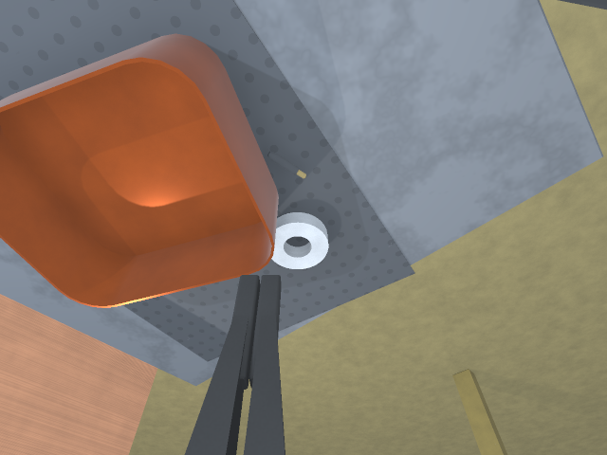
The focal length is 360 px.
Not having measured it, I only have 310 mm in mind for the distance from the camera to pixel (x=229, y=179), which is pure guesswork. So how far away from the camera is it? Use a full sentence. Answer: Relative to the camera, pixel (x=229, y=179) sits at a depth of 369 mm.
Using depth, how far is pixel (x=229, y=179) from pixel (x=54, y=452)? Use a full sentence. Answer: Measured in 3D, the distance from pixel (x=229, y=179) to pixel (x=54, y=452) is 581 mm.
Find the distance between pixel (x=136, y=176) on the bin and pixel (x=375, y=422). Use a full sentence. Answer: A string stretched from pixel (x=136, y=176) on the bin to pixel (x=375, y=422) would measure 2153 mm.
